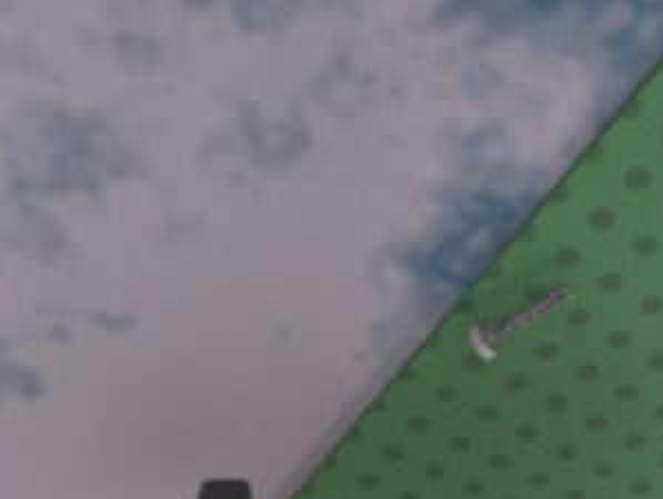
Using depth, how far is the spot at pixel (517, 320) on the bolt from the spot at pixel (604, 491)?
approximately 59 mm
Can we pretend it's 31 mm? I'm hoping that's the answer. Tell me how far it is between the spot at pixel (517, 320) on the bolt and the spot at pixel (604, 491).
approximately 59 mm
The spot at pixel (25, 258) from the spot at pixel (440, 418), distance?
approximately 89 mm
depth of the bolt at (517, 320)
approximately 177 mm
